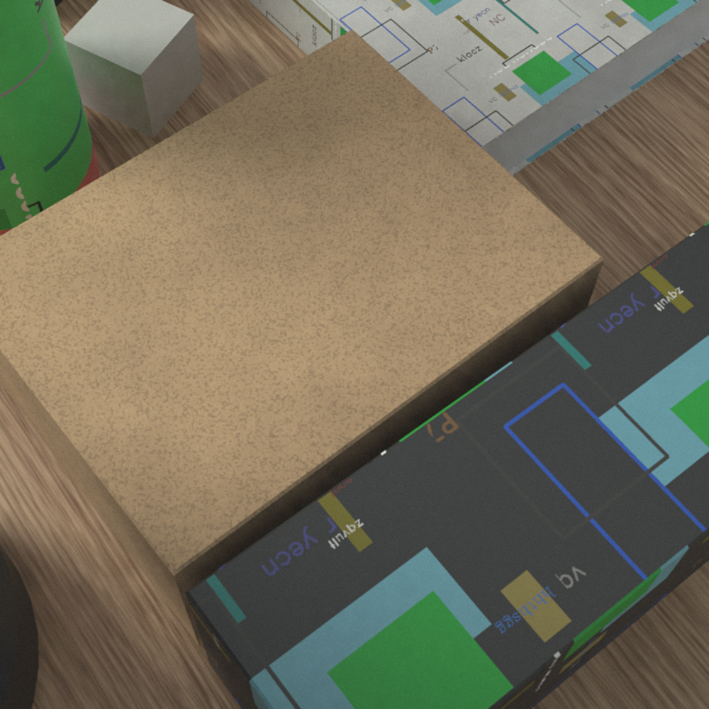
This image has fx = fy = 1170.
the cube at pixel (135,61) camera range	17 in
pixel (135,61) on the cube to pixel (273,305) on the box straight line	5 in
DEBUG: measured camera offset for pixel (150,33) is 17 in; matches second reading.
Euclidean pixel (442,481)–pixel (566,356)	2 in
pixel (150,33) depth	17 in
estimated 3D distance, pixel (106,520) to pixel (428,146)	6 in
